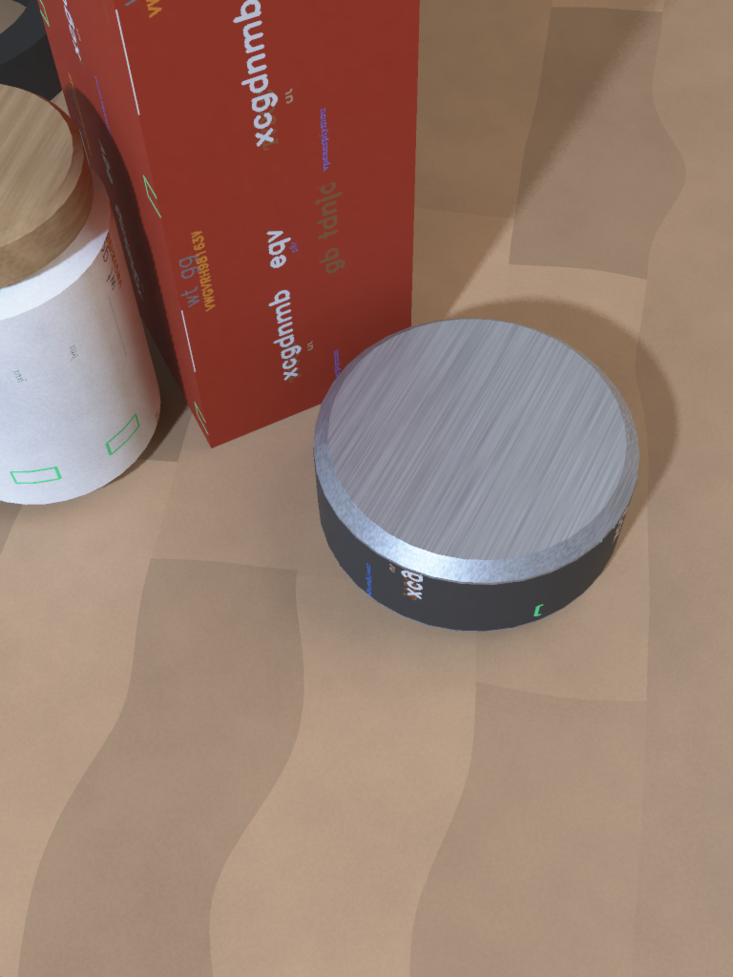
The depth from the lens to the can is 29.3 cm.
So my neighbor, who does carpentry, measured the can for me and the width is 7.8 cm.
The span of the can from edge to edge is 7.8 cm.
